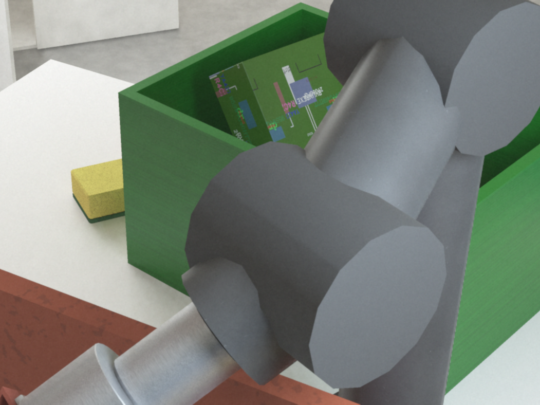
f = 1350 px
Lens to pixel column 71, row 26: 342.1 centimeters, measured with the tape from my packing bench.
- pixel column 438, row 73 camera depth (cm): 85.4
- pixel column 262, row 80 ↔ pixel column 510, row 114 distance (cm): 53.4
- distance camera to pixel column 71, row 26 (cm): 342.1
